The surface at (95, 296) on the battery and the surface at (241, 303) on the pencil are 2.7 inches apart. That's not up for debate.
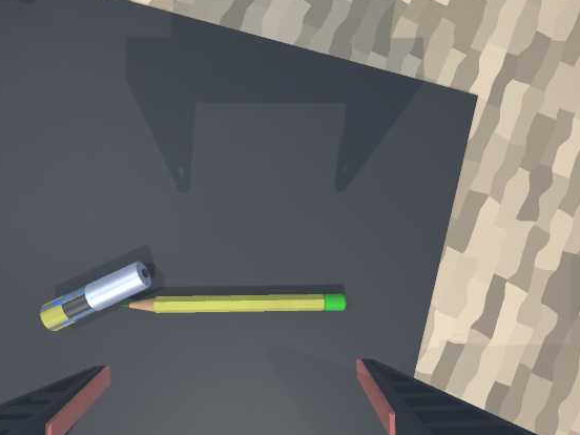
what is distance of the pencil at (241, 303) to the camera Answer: 6.8 inches from the camera.
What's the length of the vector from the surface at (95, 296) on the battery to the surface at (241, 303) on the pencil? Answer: I'll go with the given 2.7 inches.
